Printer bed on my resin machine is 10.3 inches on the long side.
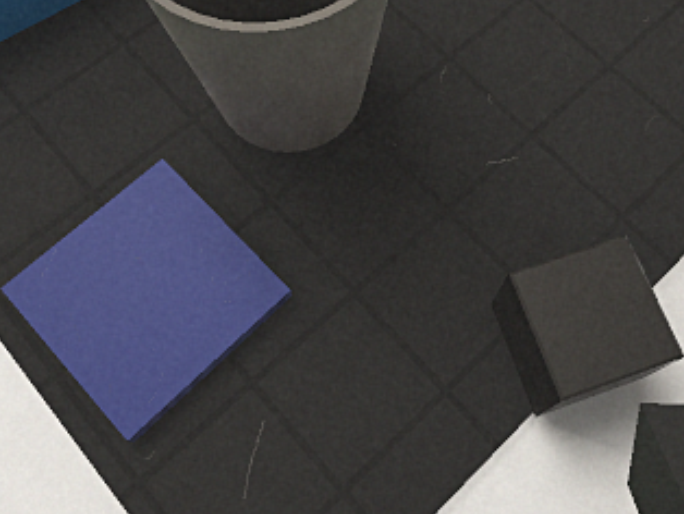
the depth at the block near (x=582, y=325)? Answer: 10.5 inches
